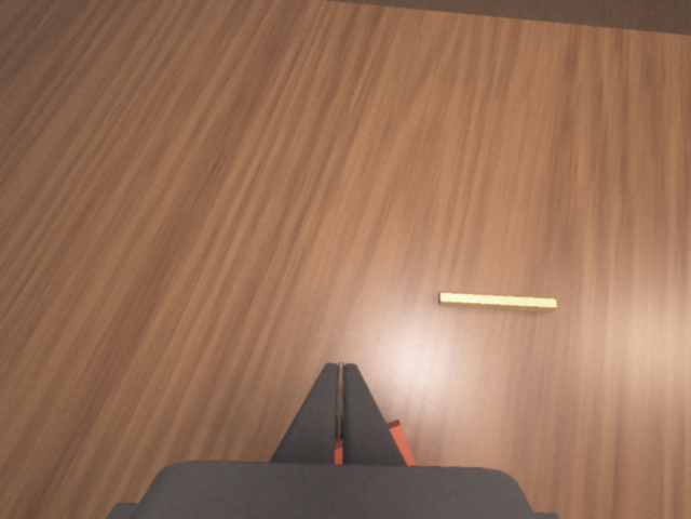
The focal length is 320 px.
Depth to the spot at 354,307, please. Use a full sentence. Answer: The spot at 354,307 has a depth from the camera of 21.5 centimetres.
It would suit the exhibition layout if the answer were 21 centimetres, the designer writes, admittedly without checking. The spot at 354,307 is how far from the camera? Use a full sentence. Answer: The spot at 354,307 has a depth from the camera of 21.5 centimetres.
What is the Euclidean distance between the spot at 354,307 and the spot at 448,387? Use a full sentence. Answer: The segment joining the spot at 354,307 and the spot at 448,387 has a length of 7.5 centimetres.
